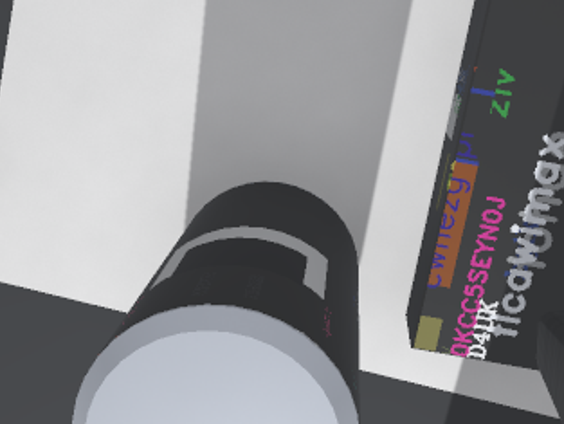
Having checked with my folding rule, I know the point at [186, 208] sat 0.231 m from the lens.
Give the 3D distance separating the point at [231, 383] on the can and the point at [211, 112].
roughly 0.102 m

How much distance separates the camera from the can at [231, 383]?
roughly 0.138 m

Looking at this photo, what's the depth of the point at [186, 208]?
0.231 m

